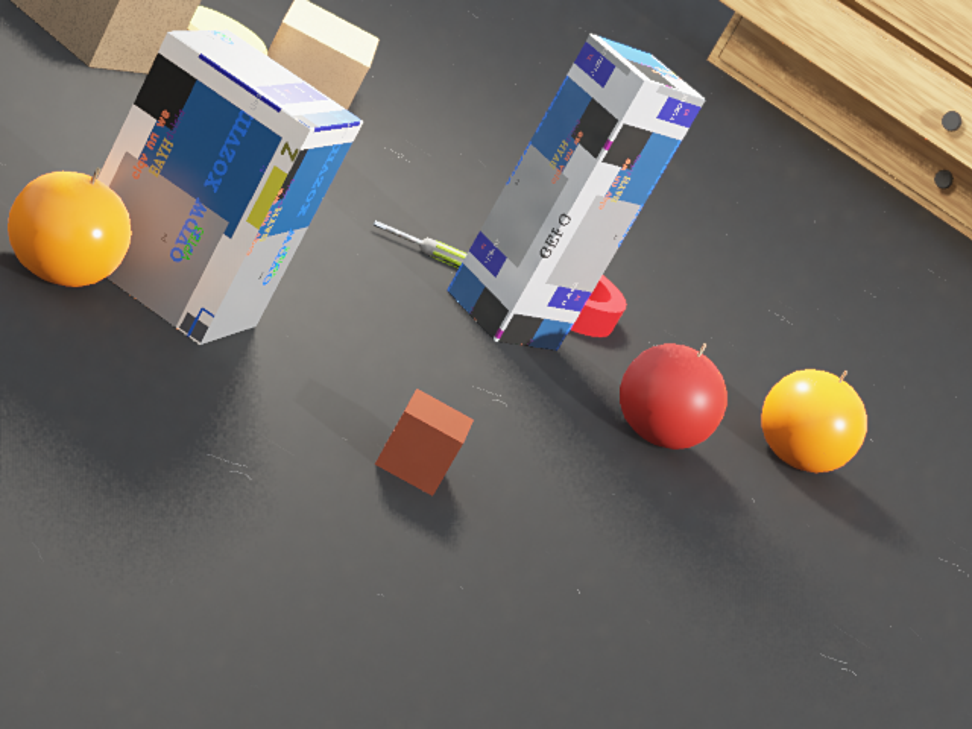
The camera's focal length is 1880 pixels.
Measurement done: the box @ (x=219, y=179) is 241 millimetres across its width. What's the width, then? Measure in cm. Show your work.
Physical size = 24.1 cm (from the question)
No estimate is needed, so the answer is 24.1 cm.
